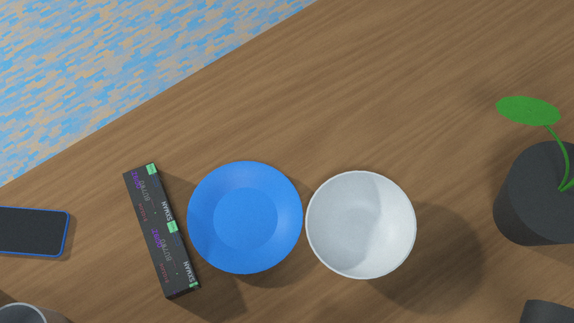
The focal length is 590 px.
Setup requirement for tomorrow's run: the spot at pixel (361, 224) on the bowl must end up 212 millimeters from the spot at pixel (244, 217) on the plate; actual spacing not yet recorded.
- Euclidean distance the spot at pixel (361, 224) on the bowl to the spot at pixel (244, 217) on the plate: 179 millimeters
